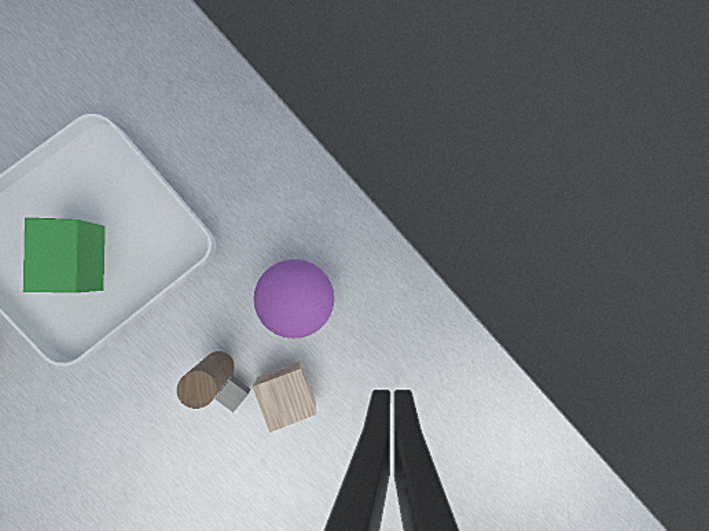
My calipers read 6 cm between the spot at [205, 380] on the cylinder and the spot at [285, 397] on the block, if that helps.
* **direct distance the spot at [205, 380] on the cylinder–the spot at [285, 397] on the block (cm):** 6
